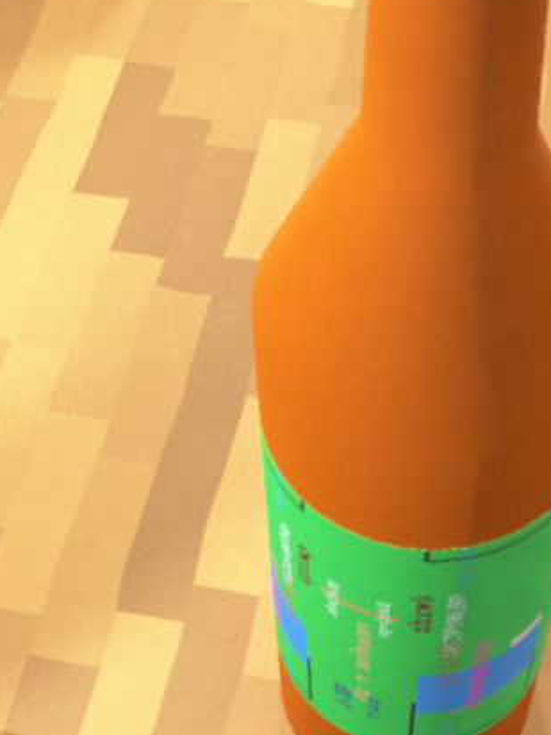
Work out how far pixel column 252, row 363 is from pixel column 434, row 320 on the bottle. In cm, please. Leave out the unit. 26
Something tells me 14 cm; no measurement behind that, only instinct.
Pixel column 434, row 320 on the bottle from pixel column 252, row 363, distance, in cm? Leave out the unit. 26
